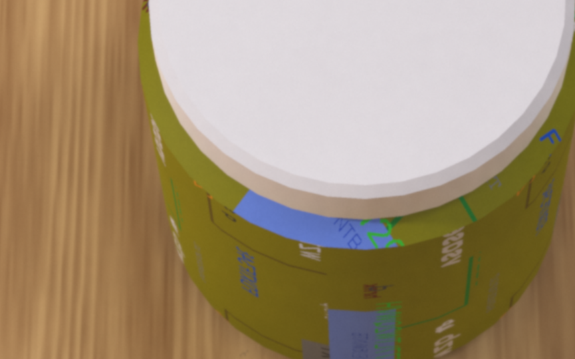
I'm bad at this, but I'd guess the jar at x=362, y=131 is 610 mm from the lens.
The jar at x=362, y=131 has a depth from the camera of 502 mm.
